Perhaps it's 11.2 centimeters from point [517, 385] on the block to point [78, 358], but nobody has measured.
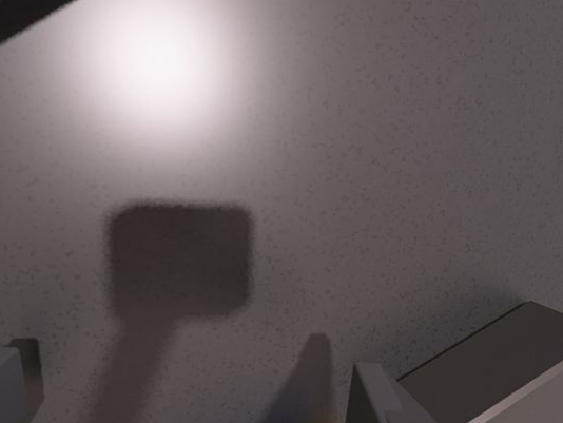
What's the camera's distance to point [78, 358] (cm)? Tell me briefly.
Point [78, 358] sits 8 centimeters from the camera.
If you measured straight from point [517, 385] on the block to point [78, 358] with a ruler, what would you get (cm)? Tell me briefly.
The distance from point [517, 385] on the block to point [78, 358] is 13.2 centimeters.
